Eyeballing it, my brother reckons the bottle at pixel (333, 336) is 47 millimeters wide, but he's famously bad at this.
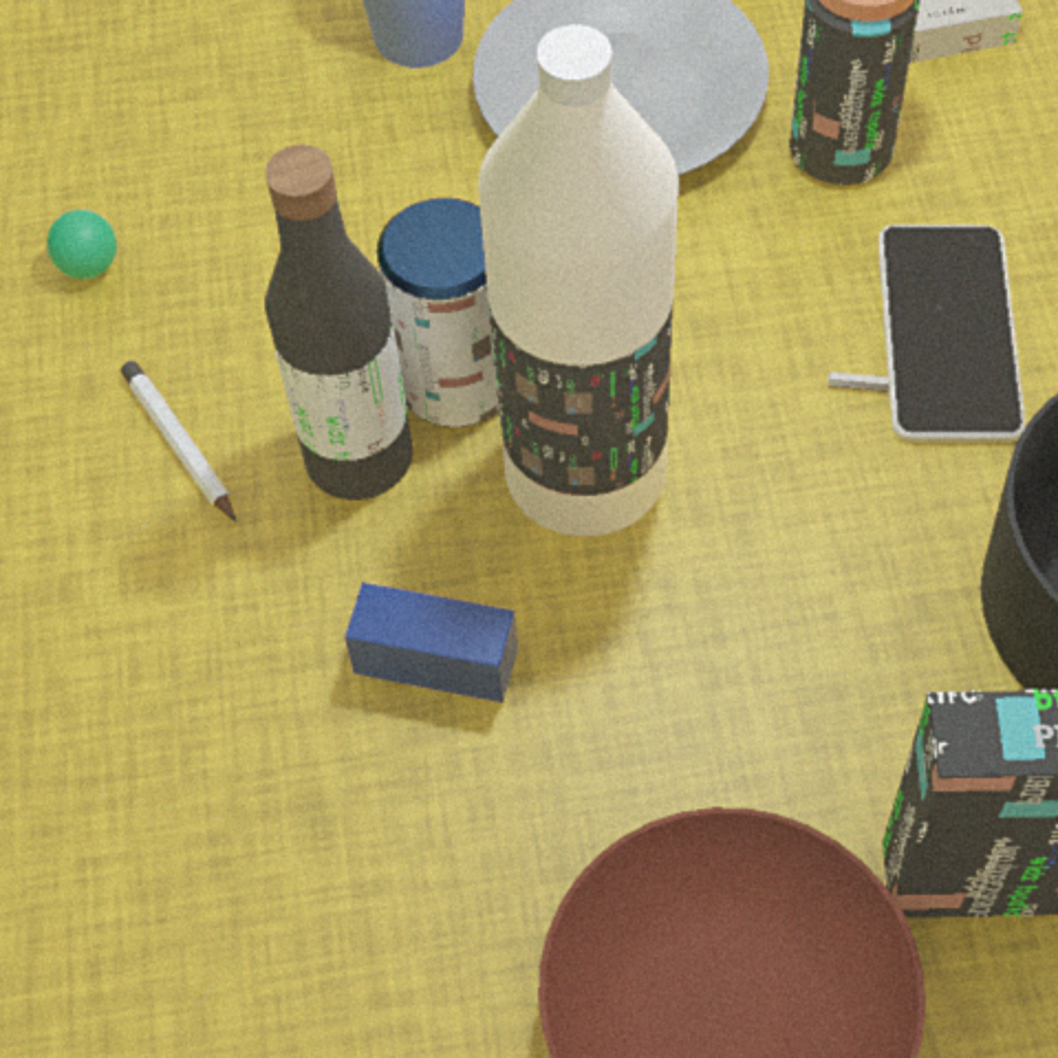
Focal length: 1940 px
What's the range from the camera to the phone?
1087 millimeters
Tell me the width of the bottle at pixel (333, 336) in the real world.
58 millimeters
